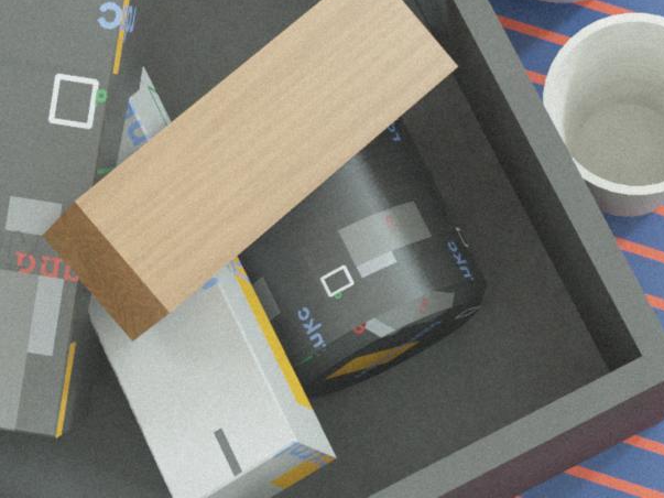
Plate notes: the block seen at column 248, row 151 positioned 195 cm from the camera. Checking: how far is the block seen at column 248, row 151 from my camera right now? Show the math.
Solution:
Distance from the camera ≈ 195.0 cm, as given
Answer: 195.0 cm
